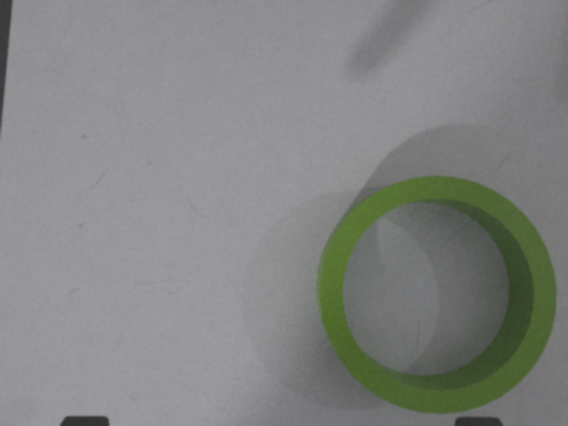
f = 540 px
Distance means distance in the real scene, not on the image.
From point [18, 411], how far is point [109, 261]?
about 76 mm
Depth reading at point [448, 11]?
about 246 mm
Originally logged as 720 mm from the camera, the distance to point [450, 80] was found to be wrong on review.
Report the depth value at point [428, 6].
about 246 mm
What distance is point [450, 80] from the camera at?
about 244 mm
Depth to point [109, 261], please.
about 240 mm
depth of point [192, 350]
about 239 mm
